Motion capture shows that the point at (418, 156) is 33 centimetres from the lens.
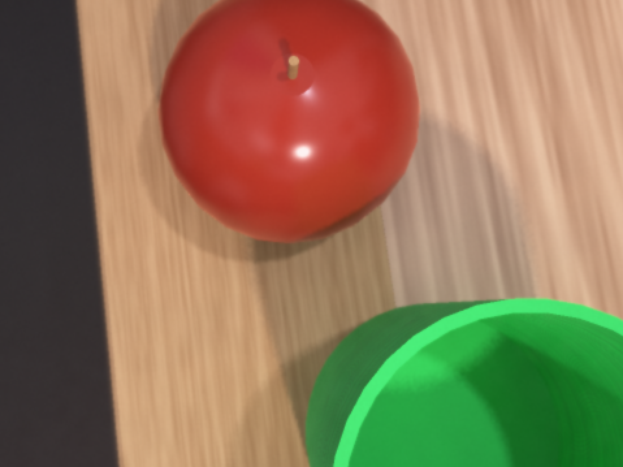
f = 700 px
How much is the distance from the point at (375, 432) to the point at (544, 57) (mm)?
It comes to 192 millimetres.

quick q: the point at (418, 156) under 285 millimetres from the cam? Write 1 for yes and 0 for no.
0

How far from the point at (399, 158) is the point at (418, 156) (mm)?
Straight line: 75 millimetres.

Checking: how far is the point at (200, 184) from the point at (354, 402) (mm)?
I get 99 millimetres.

